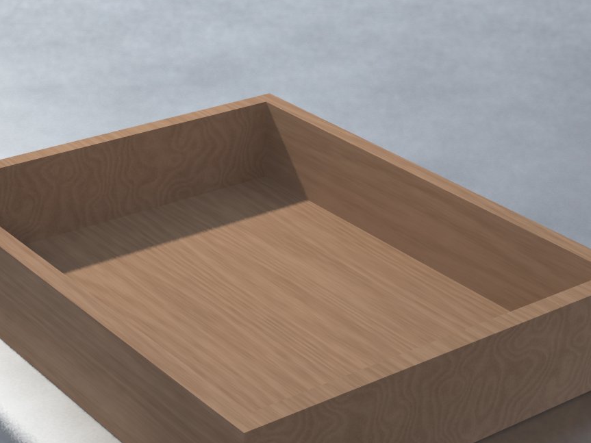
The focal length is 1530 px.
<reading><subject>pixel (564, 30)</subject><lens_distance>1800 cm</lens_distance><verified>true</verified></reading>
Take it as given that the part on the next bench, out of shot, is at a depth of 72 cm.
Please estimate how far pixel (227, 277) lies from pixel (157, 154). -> 6.8 cm
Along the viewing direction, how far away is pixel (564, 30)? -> It looks closer to 80.1 cm, so I'd double-check that 1800 cm.
